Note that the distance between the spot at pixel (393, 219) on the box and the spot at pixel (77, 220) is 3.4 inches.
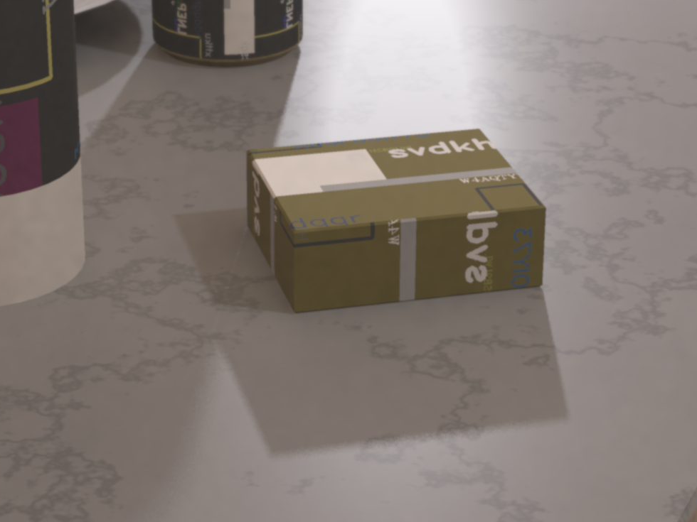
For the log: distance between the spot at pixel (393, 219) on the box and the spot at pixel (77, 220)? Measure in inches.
3.4 inches
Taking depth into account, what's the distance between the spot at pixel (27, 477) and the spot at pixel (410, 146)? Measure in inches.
About 6.7 inches
